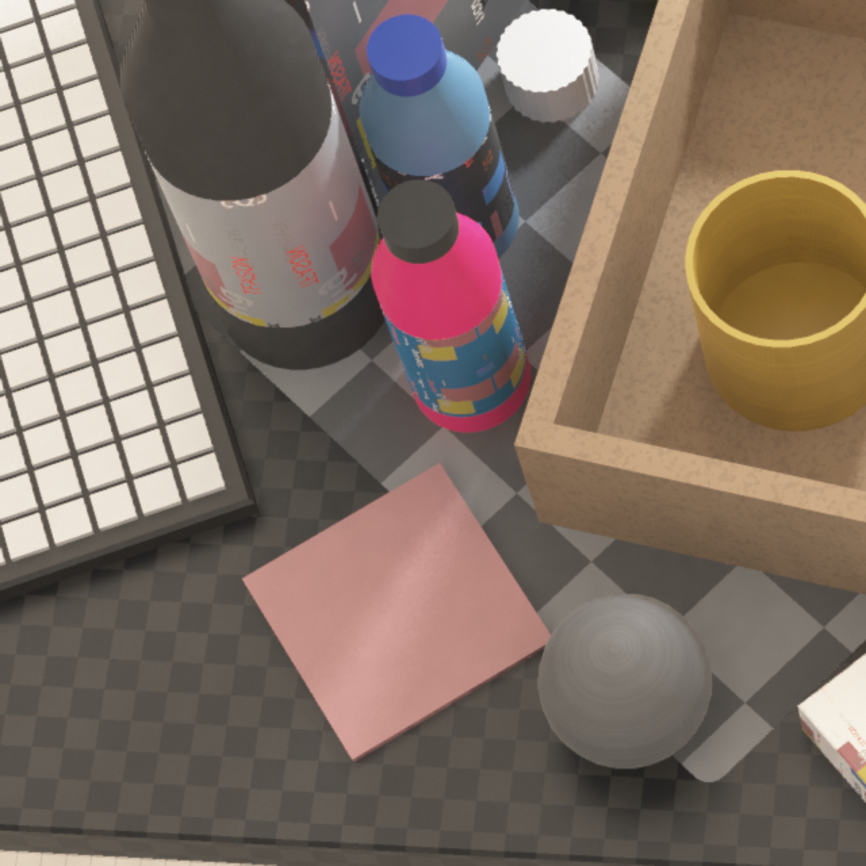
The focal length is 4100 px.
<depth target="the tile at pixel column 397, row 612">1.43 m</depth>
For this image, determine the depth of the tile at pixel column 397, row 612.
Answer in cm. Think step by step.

Depth ≈ 143.0 cm (your figure)
There's nothing to calculate: the depth is 143.0 cm.
